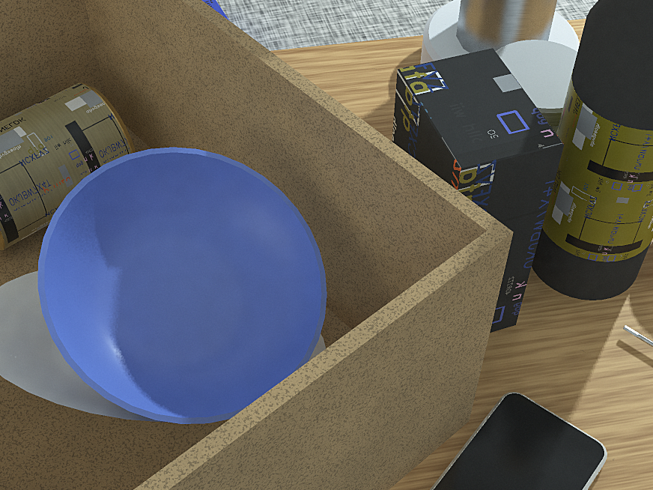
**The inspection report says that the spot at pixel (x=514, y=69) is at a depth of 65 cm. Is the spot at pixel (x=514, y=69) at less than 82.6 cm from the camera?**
yep

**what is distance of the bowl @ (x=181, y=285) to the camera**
Depth: 53.1 cm.

